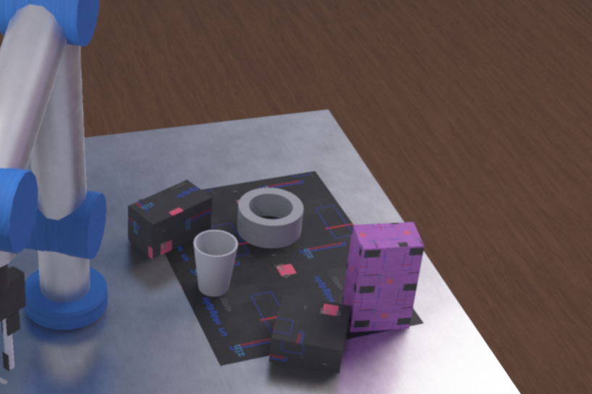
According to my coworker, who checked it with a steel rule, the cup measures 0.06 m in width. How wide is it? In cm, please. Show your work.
Physical size = 6.0 cm, as given
There's nothing to calculate: the width is 6.0 cm.
